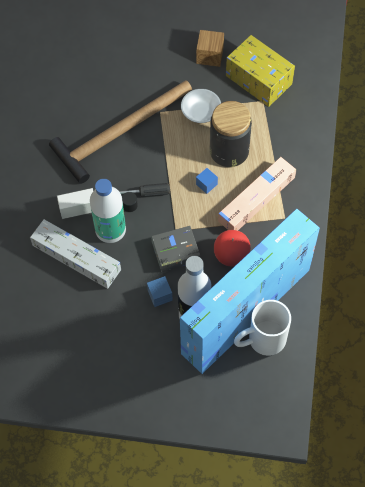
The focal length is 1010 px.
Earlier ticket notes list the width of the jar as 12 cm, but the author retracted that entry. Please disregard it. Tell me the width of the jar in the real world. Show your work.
Depth ≈ 198.8 cm
Edges: (210, 133), (250, 134)
Span in pixels = √((250 - 210)² + (134 - 133)²) = 40 px
Physical span = depth · span in pixels / focal length = 198.8 · 40 / 1010 = 7.9 cm
